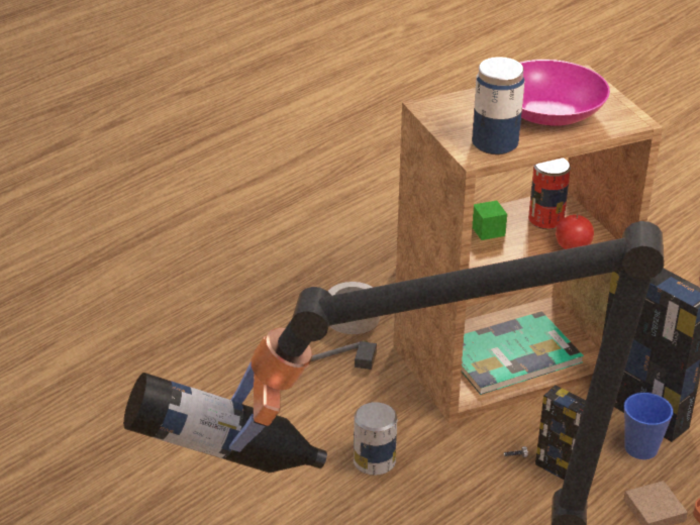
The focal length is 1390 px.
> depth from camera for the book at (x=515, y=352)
2.62 m
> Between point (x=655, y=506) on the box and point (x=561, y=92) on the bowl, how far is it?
0.72 m
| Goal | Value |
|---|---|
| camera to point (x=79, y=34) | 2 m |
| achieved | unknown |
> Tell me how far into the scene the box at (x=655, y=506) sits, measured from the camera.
2.31 m
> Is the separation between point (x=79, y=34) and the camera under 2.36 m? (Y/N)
N
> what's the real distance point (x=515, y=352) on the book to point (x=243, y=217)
0.74 m
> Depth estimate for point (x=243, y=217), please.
3.05 m
